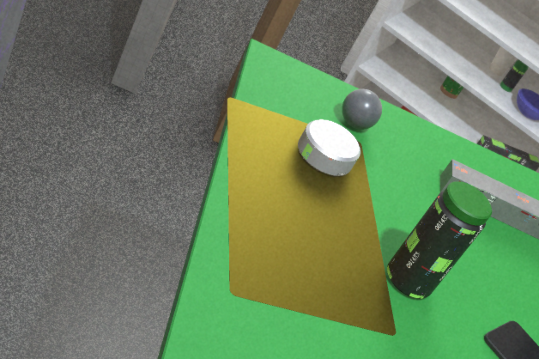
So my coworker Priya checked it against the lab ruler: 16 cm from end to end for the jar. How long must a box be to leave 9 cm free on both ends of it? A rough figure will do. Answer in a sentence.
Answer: It works out to 34 cm.
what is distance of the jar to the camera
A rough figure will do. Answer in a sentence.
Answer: The camera is 107 cm from the jar.
